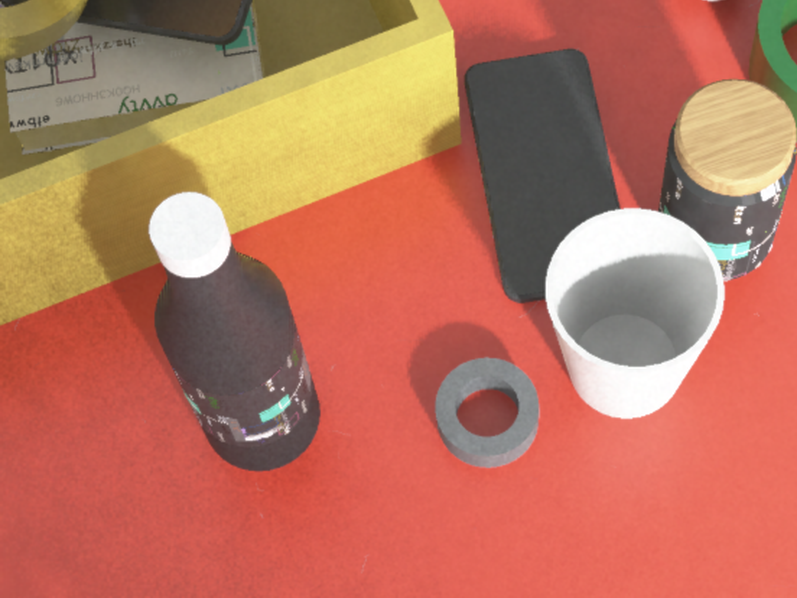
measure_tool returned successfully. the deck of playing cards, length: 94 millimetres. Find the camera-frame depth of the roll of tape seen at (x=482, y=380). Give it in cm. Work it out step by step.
True span ≈ 5.0 cm
Edge pixels: (436, 413), (537, 413)
Span in pixels = 537 − 436 = 101 px
Focal length ≈ 1900 px
Depth = focal length × true span ÷ span in pixels = 1900 × 5.0 ÷ 101 = 94.1 cm
